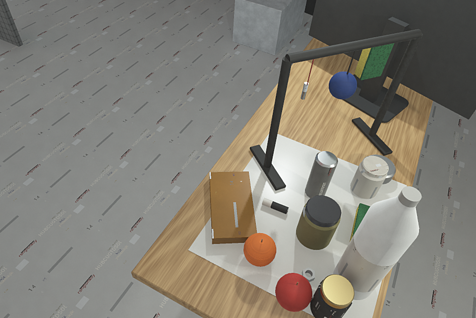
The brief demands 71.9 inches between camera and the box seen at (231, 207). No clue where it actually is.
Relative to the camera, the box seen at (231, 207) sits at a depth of 34.8 inches.
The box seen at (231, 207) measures 4 inches across.
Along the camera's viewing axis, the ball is 34.1 inches out.
